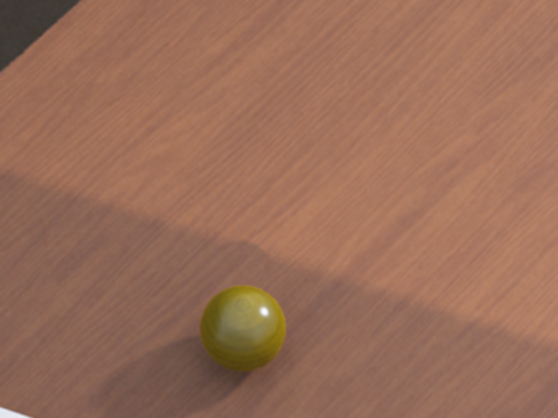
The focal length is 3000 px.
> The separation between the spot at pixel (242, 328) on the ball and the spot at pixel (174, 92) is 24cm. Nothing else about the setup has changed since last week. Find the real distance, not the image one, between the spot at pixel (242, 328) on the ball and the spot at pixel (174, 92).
According to the information above, 24cm.
